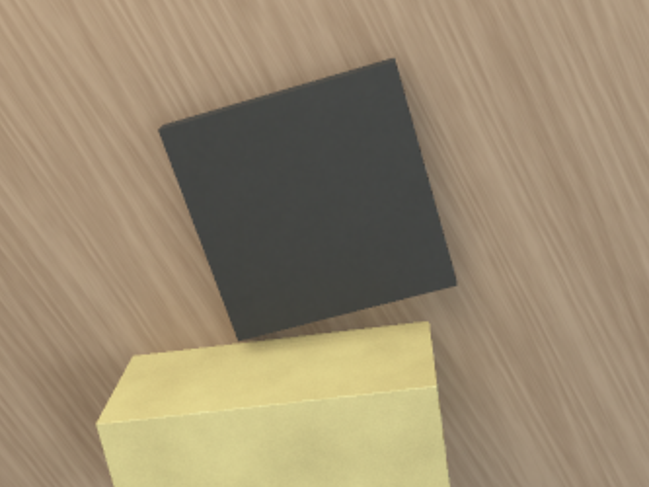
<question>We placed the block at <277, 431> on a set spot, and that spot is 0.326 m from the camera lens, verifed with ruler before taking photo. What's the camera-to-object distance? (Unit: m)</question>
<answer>0.326 m</answer>
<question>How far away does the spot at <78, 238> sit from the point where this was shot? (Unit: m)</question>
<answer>about 0.359 m</answer>
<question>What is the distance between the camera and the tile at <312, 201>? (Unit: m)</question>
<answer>about 0.338 m</answer>
